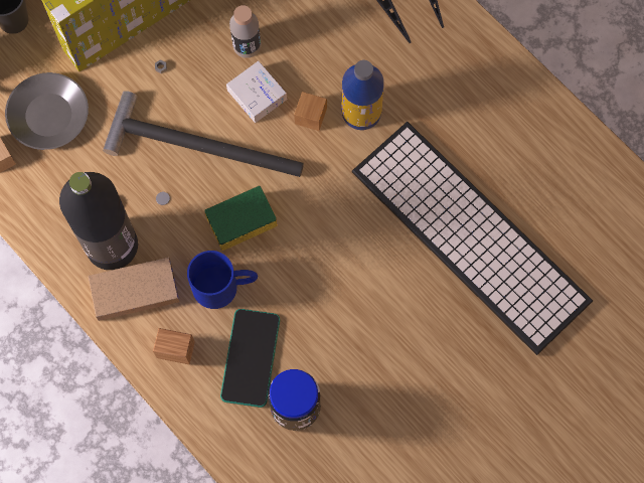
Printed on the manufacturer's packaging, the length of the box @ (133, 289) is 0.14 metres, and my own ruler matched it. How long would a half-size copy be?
0.07 metres
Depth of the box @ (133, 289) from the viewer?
2.37 metres
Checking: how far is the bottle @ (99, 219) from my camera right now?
2.17 metres
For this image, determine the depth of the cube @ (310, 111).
2.45 metres
